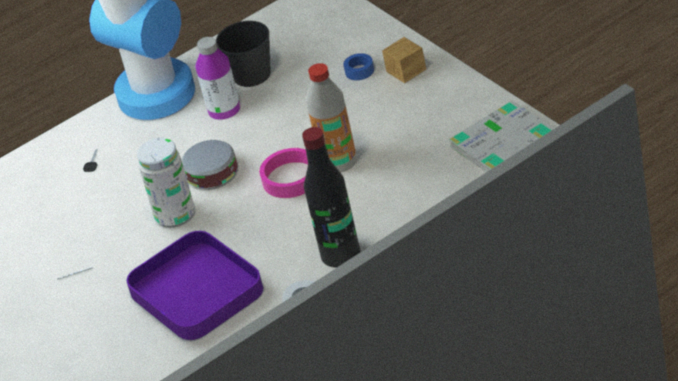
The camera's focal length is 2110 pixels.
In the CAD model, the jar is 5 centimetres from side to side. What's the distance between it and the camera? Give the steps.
True span = 5.0 cm, as given
Opposite edges: (145, 187), (185, 175)
Apparent span = √((185 - 145)² + (187 - 175)²) = 42 px
Distance from the camera = focal length × true span / apparent span = 2110 × 5.0 / 42 = 251.2 cm
